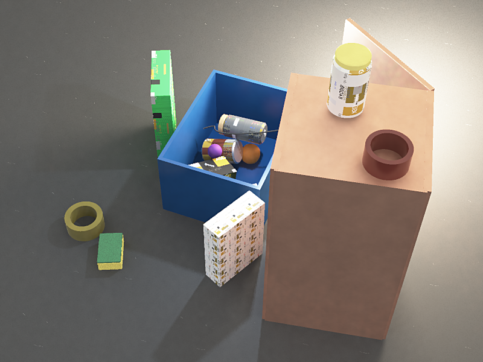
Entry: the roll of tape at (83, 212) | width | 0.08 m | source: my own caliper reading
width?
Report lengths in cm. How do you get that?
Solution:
Actual span = 8.0 cm (your figure)
Answer: 8.0 cm
